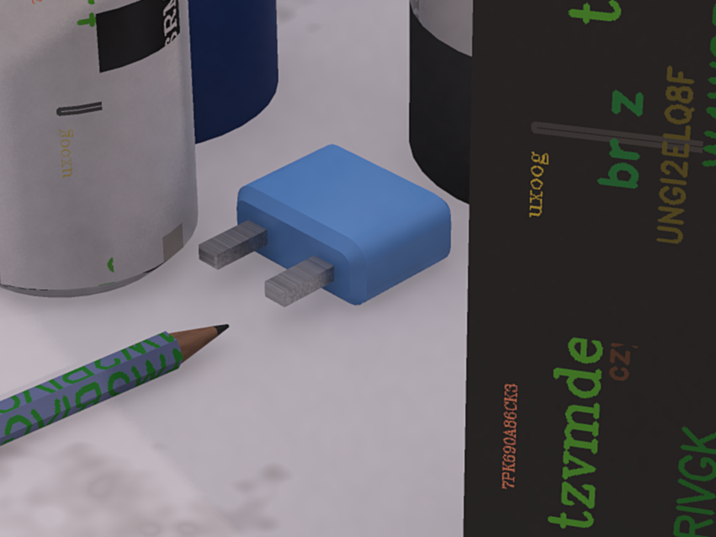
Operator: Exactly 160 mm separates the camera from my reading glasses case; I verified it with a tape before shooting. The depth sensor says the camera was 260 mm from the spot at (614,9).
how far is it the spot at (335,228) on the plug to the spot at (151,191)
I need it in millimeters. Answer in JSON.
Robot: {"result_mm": 31}
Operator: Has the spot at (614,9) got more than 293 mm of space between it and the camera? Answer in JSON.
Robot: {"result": false}
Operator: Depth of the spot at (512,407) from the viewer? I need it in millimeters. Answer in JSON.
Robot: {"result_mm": 291}
